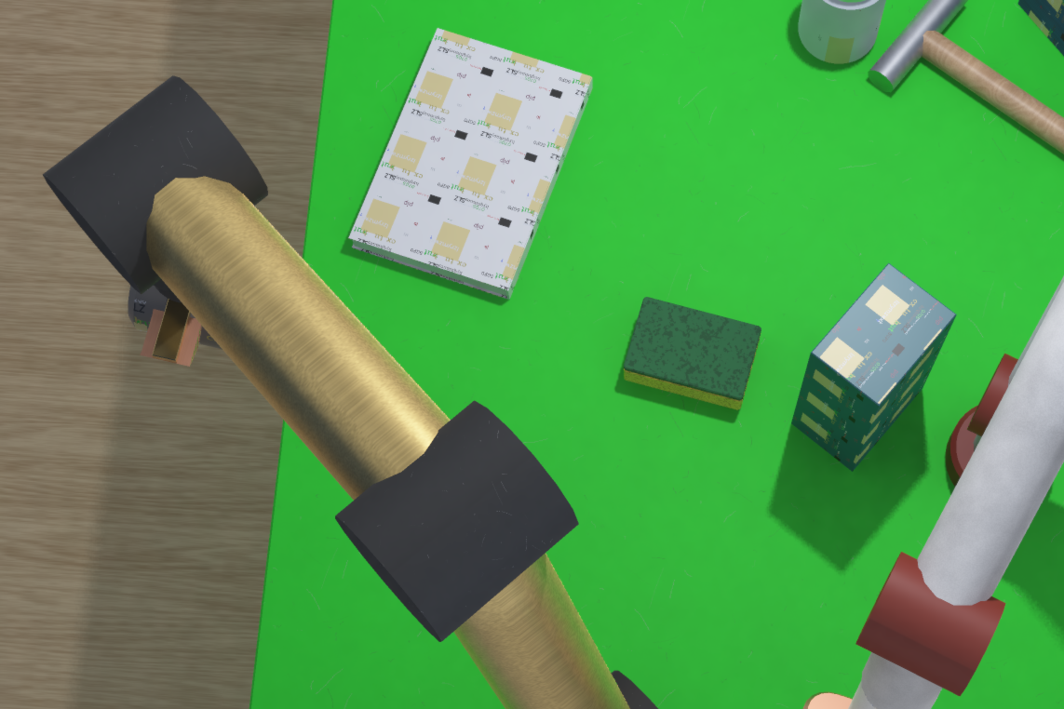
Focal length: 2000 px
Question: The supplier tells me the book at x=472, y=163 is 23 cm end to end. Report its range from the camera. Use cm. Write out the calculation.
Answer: True size ≈ 23.0 cm, as given
Endpoints: (427, 272), (514, 52)
Size in the image = √((514 - 427)² + (272 - 52)²) = 237 px
Distance = focal length × true size / size in the image = 2000 × 23.0 / 237 = 194.1 cm
